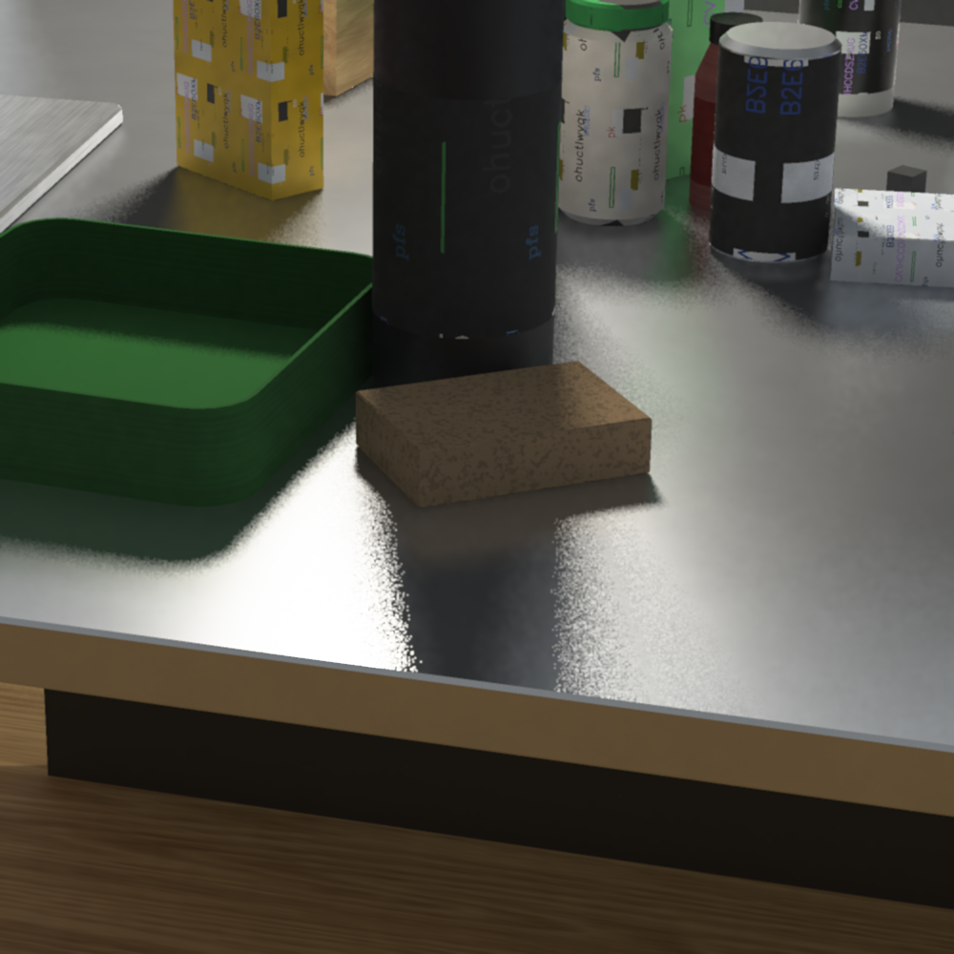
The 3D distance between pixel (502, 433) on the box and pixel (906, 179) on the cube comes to 0.49 m.
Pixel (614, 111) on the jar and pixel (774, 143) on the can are 0.1 m apart.
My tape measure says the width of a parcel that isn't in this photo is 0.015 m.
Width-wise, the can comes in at 0.06 m.
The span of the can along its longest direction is 0.13 m.
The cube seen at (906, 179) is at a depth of 1.67 m.
